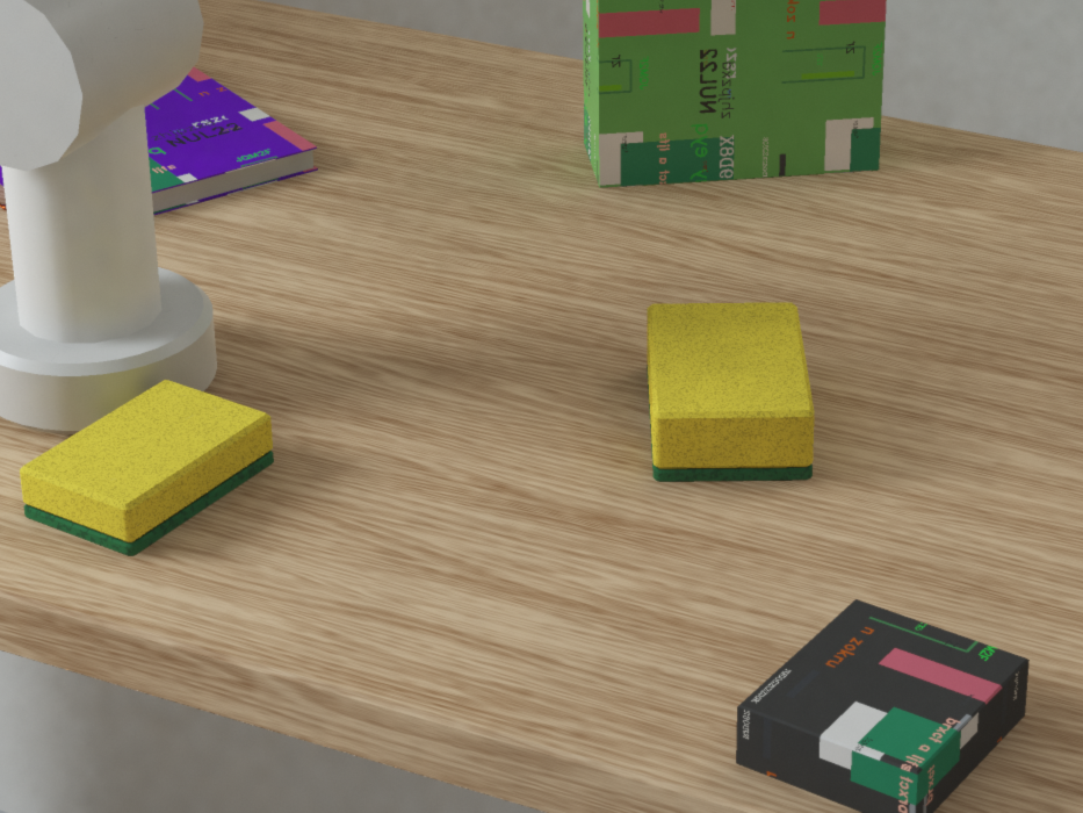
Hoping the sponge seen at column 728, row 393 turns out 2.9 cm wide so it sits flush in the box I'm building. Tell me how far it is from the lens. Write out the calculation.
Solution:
Real size ≈ 6.9 cm
Edges: (648, 392), (810, 391)
Apparent size = √((810 - 648)² + (392 - 391)²) = 162 px
Focal length ≈ 2870 px
Depth = focal length · real size / apparent size = 2870 · 6.9 / 162 = 122.2 cm
